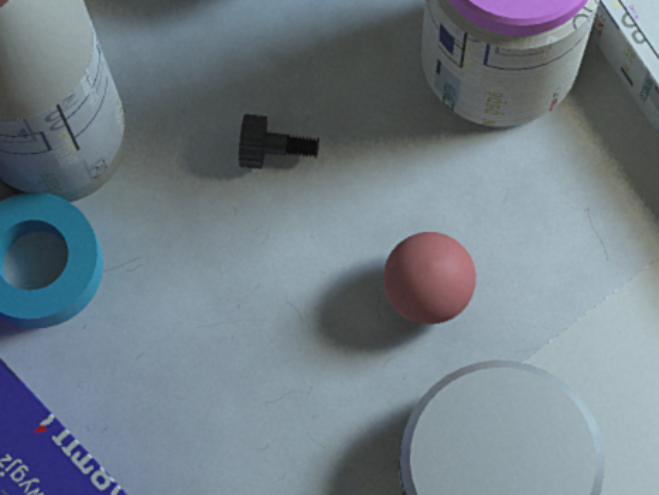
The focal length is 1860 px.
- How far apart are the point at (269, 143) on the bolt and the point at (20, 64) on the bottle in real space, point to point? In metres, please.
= 0.158
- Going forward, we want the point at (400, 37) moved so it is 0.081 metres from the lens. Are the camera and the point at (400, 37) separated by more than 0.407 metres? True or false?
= True.
